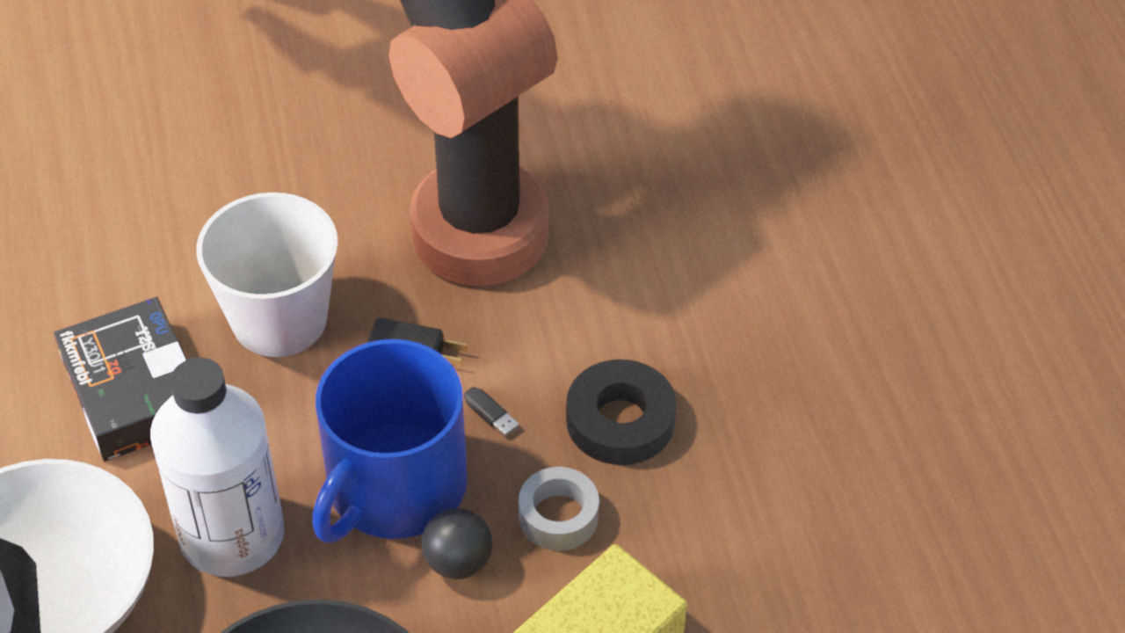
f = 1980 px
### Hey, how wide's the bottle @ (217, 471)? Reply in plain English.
The physical width of the bottle @ (217, 471) comes out to 63mm.

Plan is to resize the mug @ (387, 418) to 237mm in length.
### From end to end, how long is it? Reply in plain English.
The overall length of the mug @ (387, 418) works out to 122mm.

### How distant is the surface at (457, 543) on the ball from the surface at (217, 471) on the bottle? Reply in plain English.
Measured in 3D, the distance from the surface at (217, 471) on the bottle to the surface at (457, 543) on the ball is 151mm.

